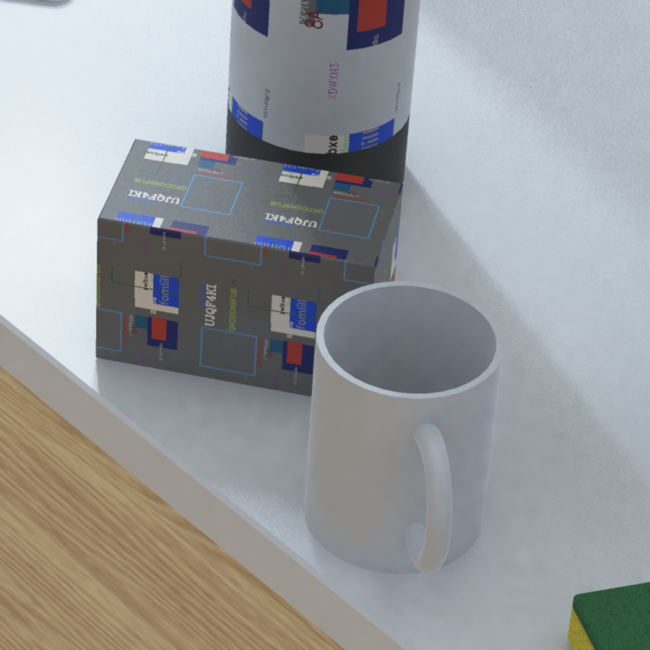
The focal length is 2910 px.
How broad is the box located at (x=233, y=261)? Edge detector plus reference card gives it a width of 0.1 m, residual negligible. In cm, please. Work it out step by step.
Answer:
Real span ~ 10.0 cm (your figure)
Answer: 10.0 cm
